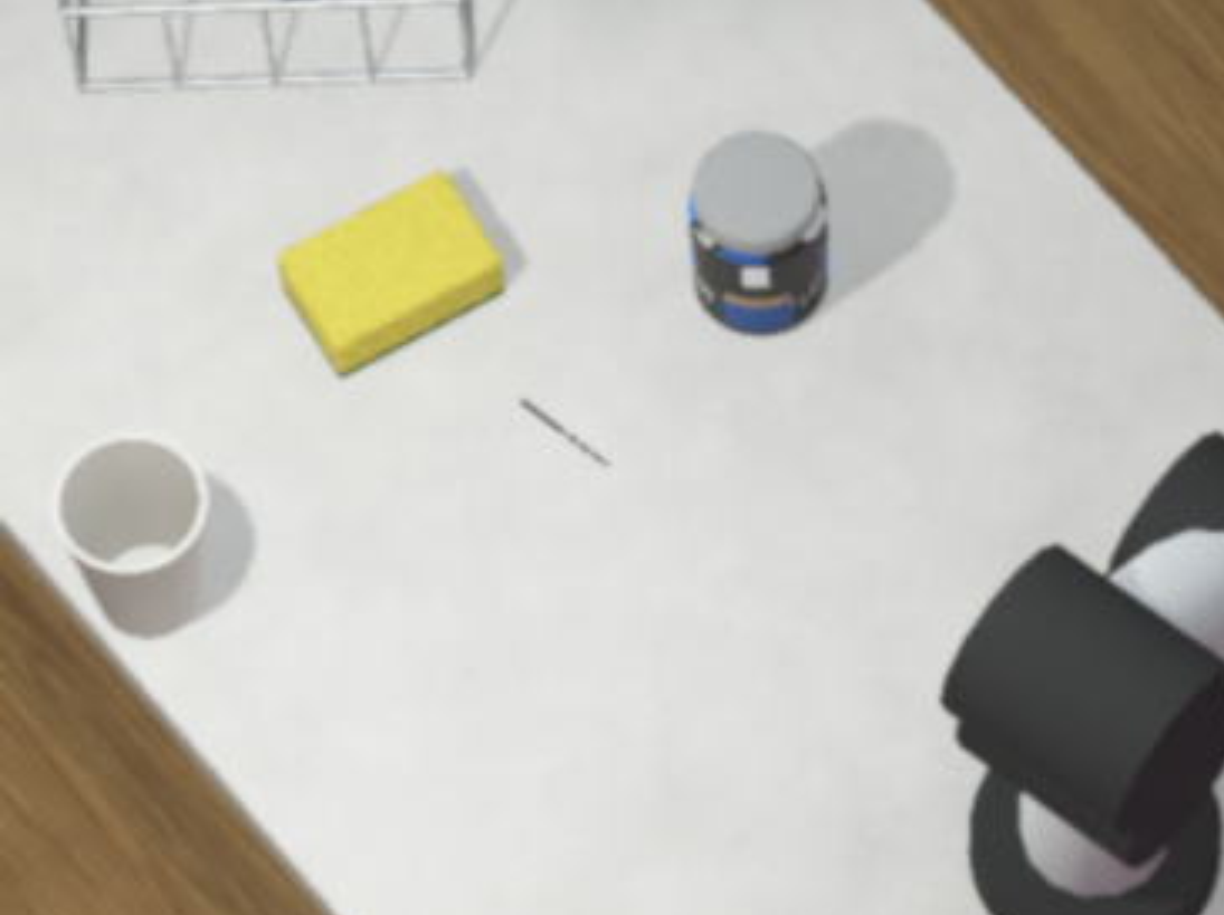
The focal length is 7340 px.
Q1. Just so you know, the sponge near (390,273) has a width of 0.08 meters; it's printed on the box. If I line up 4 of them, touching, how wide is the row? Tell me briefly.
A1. That would be 0.32 meters.

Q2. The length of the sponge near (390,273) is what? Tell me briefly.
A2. It's 0.12 meters long.

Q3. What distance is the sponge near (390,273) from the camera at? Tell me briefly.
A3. The camera is 4.31 meters from the sponge near (390,273).

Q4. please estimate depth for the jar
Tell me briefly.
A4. 4.24 meters from the camera.

